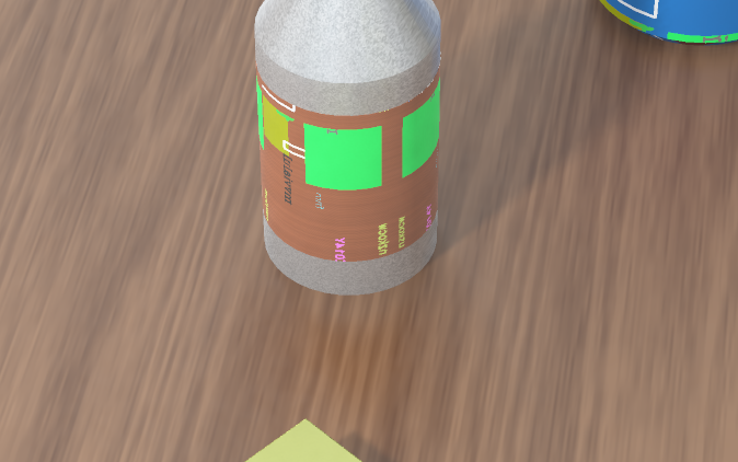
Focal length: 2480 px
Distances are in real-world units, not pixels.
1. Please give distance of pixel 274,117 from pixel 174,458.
Approx. 10.8 centimetres
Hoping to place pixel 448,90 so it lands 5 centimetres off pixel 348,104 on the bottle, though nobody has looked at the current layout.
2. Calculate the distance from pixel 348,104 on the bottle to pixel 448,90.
Approx. 13.4 centimetres
